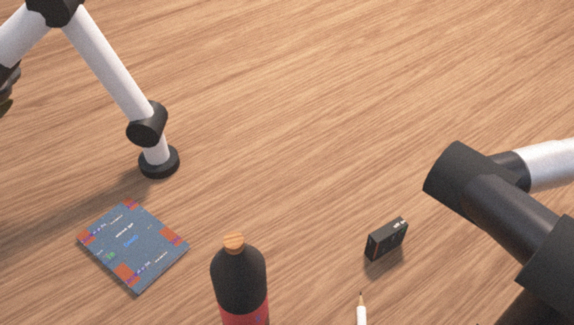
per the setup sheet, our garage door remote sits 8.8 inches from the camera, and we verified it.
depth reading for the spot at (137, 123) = 38.7 inches
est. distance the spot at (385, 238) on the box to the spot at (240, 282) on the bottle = 14.7 inches
